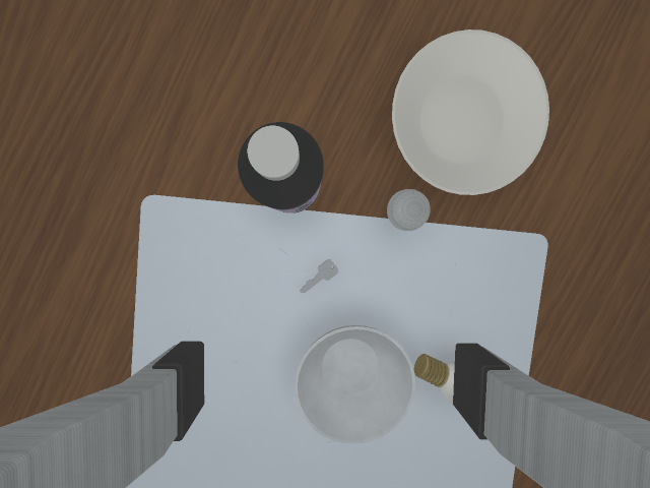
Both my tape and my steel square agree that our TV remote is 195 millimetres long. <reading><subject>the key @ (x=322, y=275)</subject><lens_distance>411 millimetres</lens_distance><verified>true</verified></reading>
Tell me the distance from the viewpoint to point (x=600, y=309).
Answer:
437 millimetres
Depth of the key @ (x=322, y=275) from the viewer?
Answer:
411 millimetres
